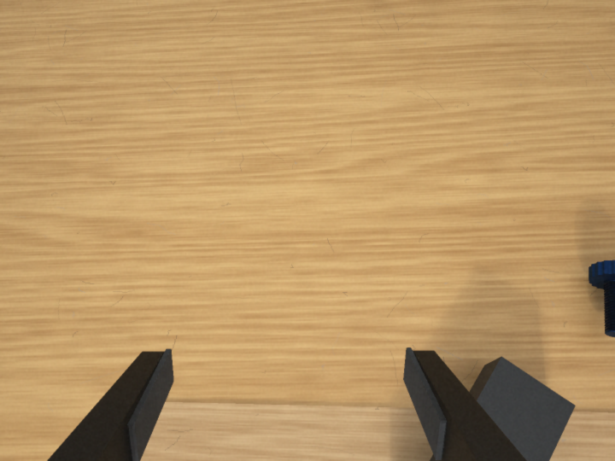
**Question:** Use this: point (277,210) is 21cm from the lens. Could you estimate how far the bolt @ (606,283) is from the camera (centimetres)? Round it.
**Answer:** 18

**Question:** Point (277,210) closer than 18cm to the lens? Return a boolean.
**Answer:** False

